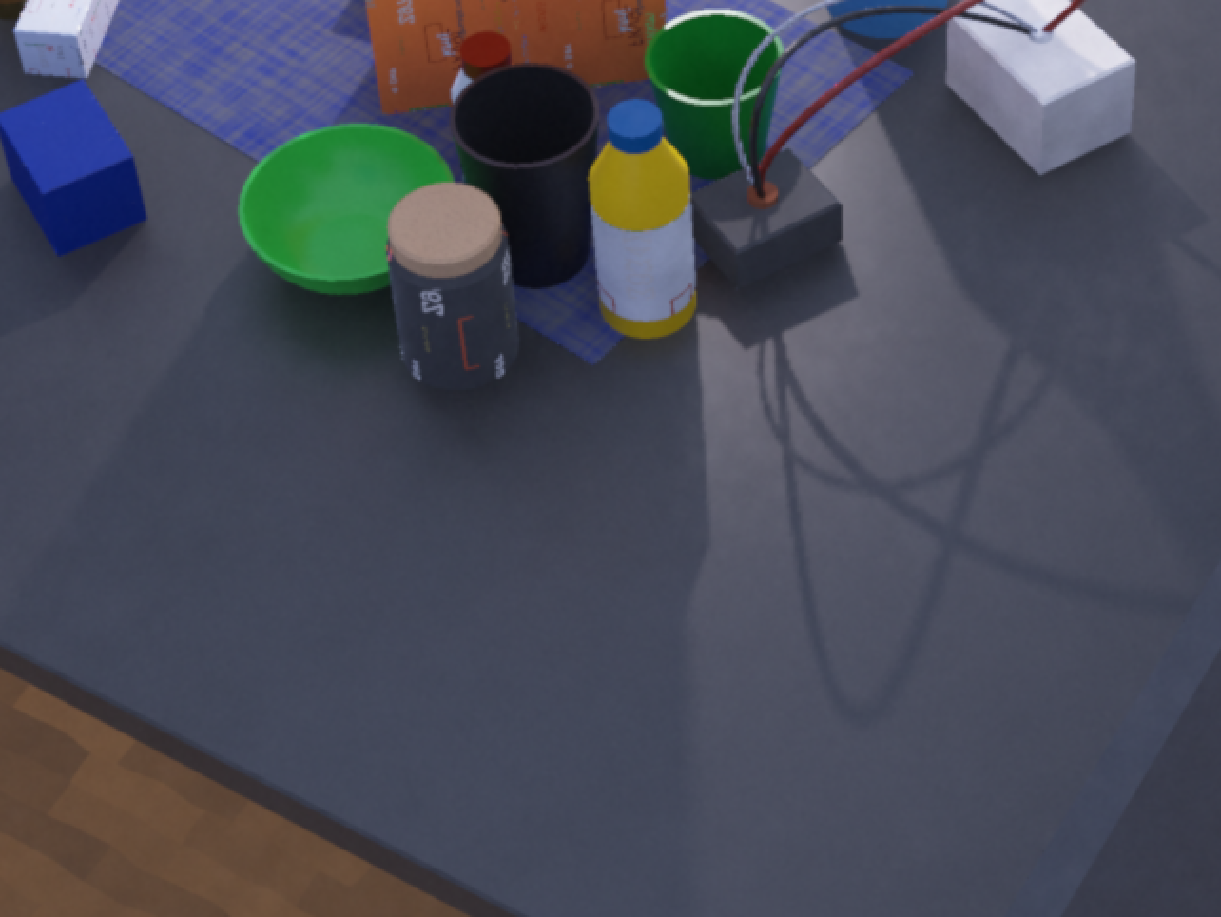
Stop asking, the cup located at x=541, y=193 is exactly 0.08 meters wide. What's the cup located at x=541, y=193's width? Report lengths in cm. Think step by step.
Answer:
True span = 8.0 cm, as given
There's nothing to calculate: the width is 8.0 cm.
